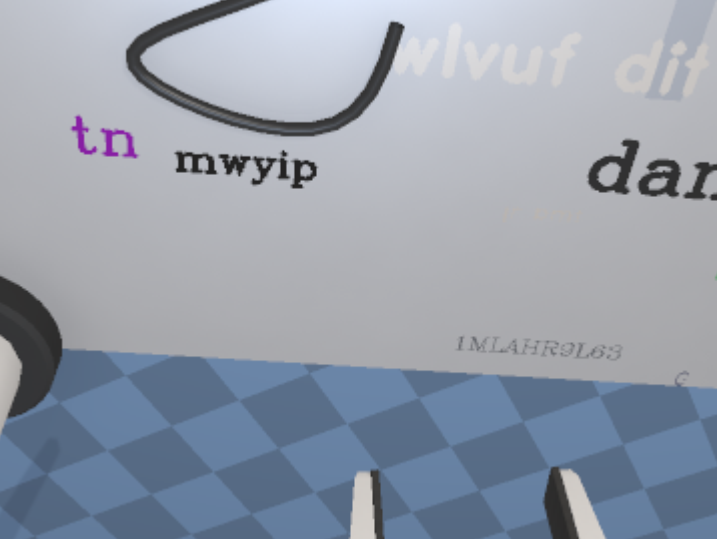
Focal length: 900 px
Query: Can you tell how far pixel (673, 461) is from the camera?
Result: Its depth is about 529 mm.
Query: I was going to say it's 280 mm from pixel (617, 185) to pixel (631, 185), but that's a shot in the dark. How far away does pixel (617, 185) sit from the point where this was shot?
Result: 413 mm.
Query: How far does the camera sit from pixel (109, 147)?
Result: 394 mm.
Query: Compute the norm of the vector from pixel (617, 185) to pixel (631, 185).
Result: About 6 mm apart.
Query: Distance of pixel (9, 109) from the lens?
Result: Close to 381 mm.
